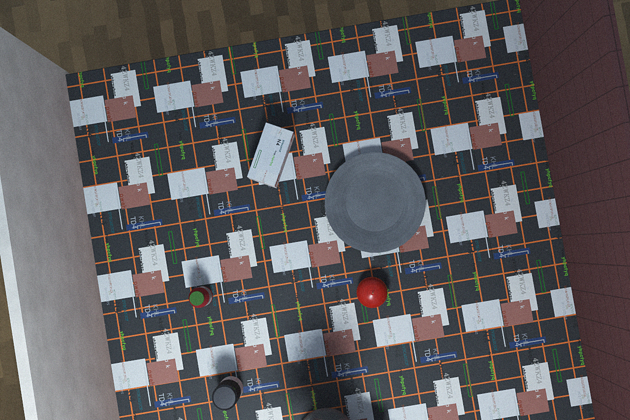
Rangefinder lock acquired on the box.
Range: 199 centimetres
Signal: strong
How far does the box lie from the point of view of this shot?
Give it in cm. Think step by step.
Depth = 199.0 cm, as given
Answer: 199.0 cm
